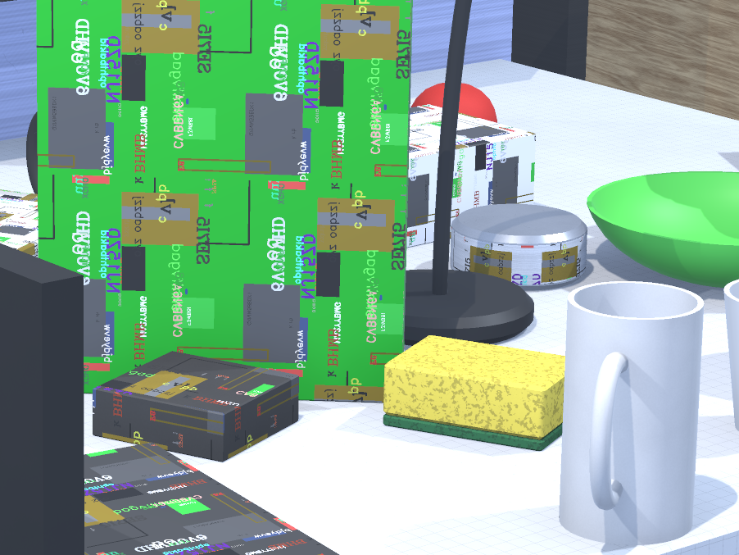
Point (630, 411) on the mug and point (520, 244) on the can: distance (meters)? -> 0.44 m.
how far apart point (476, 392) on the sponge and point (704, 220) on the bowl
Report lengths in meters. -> 0.44 m.
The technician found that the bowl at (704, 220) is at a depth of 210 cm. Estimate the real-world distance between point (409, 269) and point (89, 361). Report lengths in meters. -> 0.32 m.
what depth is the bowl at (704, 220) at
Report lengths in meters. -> 2.1 m.
